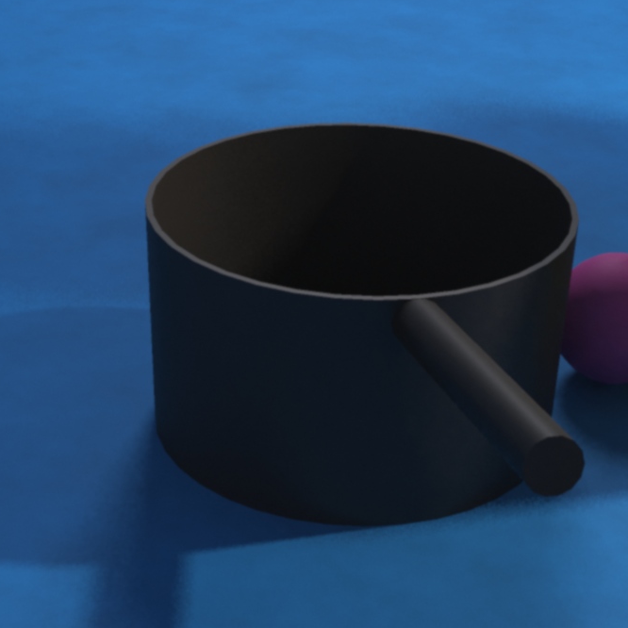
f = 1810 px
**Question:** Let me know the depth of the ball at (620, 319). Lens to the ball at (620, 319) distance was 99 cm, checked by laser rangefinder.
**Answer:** 99 cm

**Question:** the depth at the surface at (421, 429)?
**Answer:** 87.6 cm

